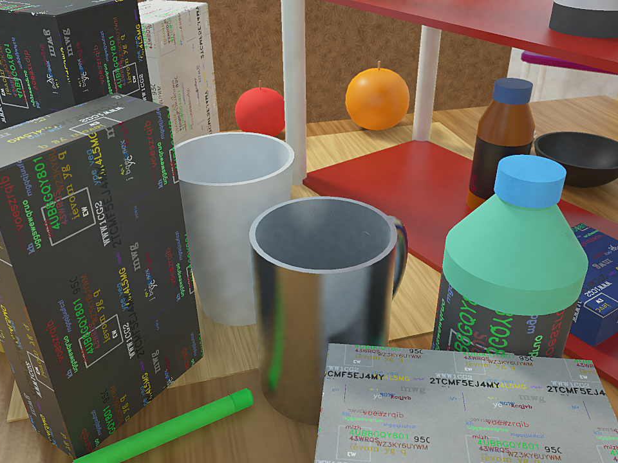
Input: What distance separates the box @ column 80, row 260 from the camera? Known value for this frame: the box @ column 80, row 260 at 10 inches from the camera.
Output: 10 inches
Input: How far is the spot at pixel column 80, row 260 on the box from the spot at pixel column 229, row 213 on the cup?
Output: 3.5 inches
